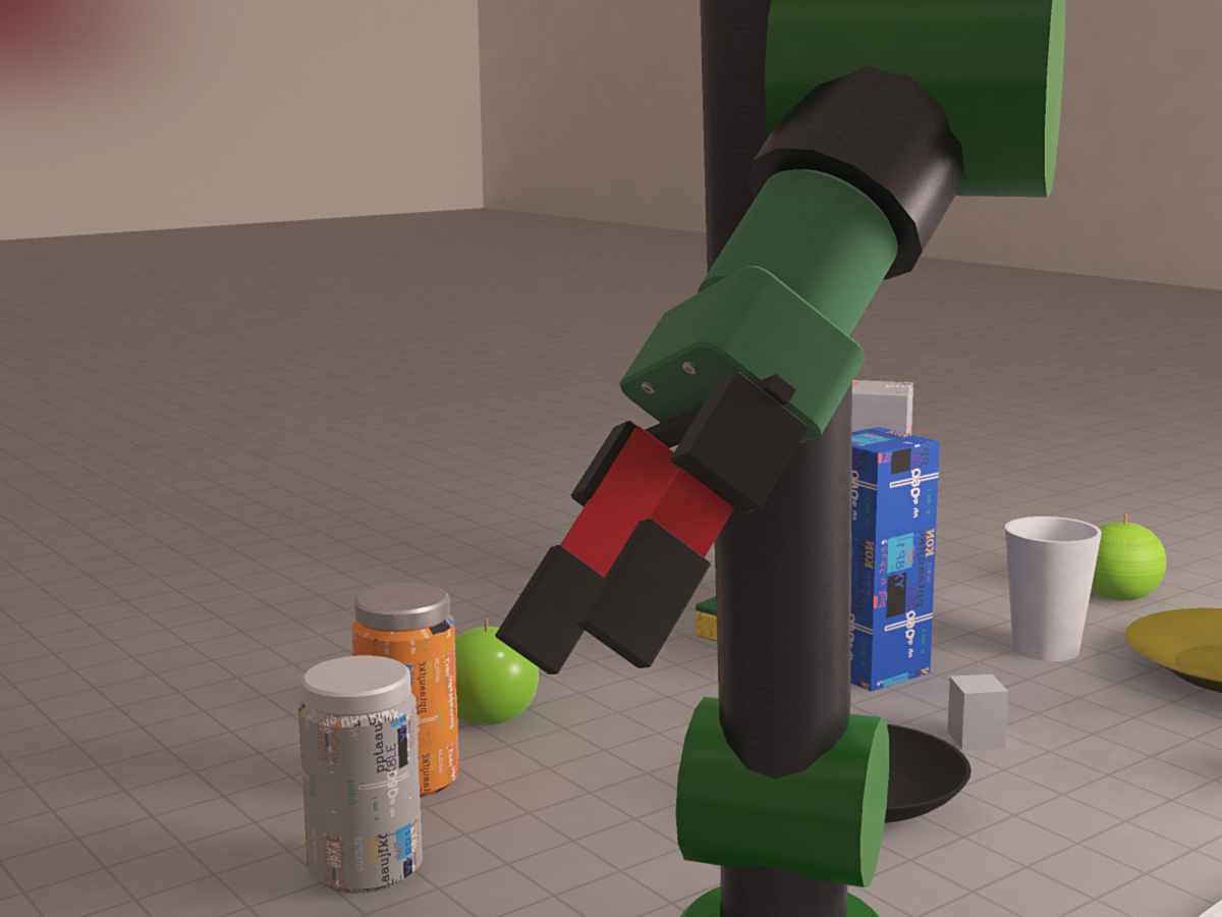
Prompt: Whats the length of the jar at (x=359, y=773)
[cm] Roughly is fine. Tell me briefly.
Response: About 14cm.

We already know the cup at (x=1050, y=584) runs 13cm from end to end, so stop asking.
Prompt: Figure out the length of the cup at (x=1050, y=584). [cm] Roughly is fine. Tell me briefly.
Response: 13cm, as you mentioned.

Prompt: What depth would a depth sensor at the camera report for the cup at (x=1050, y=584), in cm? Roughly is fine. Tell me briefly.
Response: 136cm from the camera.

